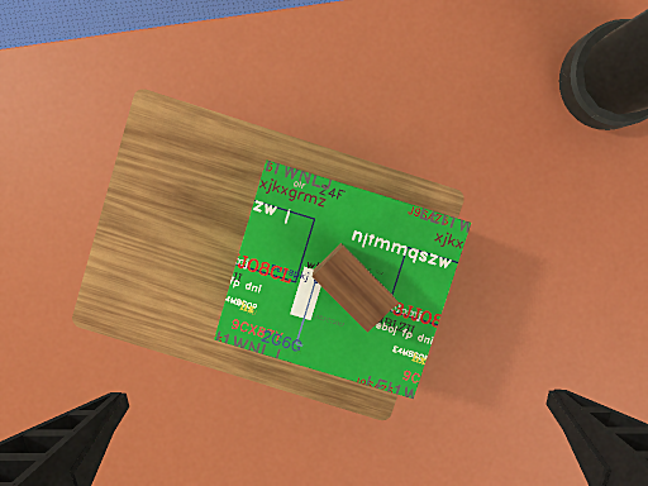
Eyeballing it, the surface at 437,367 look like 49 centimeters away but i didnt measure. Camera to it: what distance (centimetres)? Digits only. 39.3
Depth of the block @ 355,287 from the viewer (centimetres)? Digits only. 27.8
